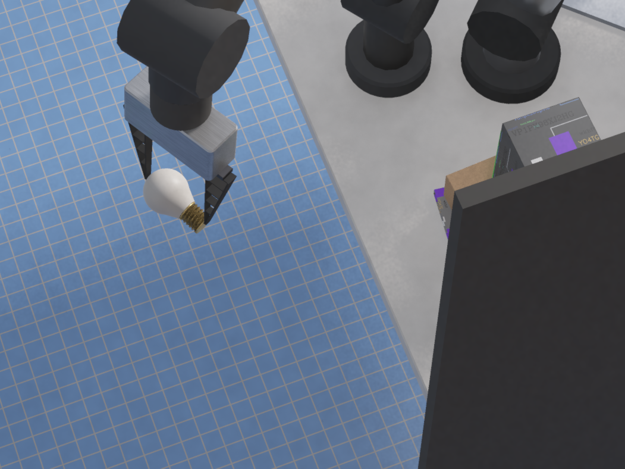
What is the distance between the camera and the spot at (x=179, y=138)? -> 184 cm or so.
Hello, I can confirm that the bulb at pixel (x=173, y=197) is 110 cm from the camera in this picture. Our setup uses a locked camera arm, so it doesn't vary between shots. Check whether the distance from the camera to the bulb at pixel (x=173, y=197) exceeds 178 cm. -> No
